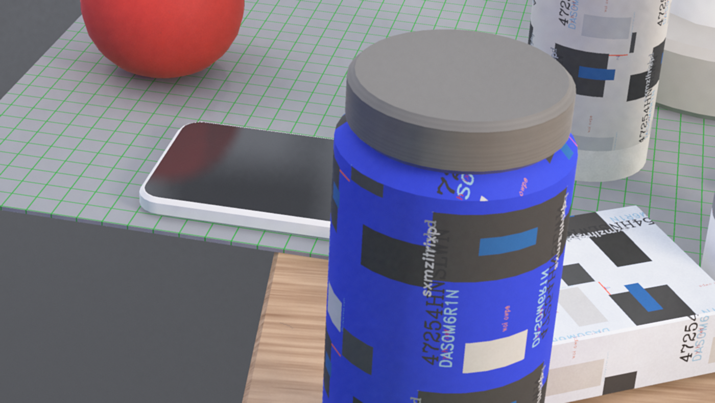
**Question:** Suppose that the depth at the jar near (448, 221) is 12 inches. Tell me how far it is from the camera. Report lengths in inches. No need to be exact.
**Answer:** 12 inches.

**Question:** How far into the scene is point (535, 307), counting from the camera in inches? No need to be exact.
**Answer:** About 13 inches.

